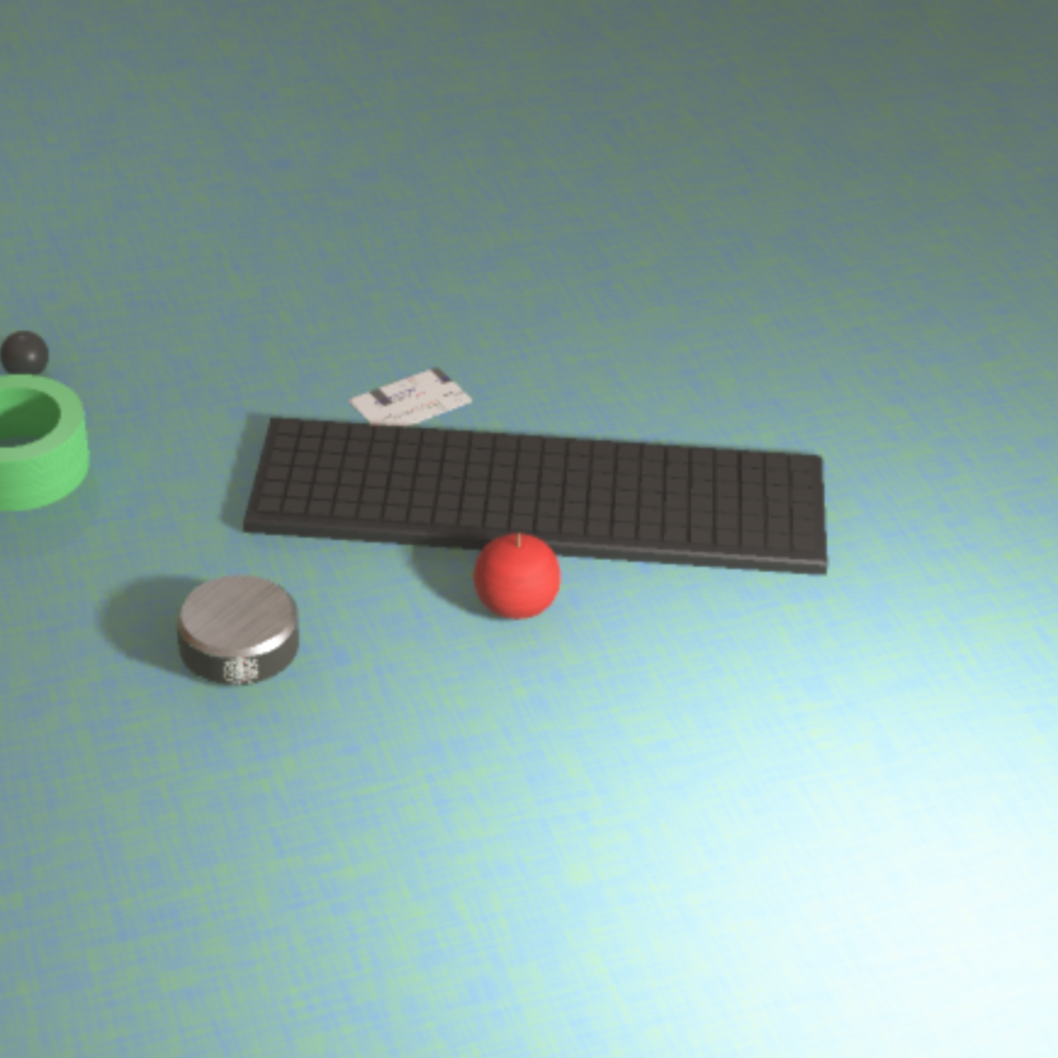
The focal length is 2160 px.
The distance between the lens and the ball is 1.74 m.
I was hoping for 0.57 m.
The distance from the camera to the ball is 1.74 m.
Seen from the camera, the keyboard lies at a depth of 1.64 m.
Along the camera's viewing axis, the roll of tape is 1.7 m out.
